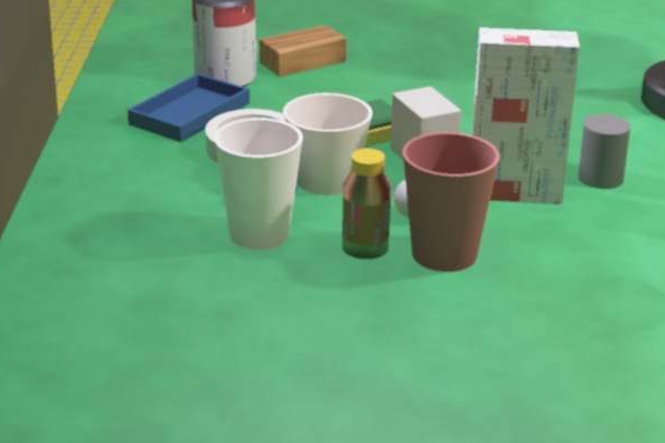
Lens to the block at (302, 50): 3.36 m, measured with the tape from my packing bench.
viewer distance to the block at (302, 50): 3.36 m.
